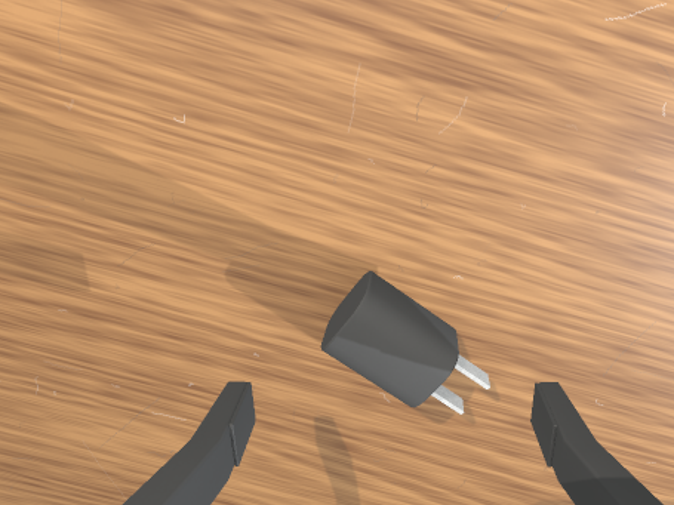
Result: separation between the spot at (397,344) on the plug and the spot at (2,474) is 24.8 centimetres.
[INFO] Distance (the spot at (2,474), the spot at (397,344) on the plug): 24.8 centimetres
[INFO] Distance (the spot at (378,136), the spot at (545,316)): 10.6 centimetres
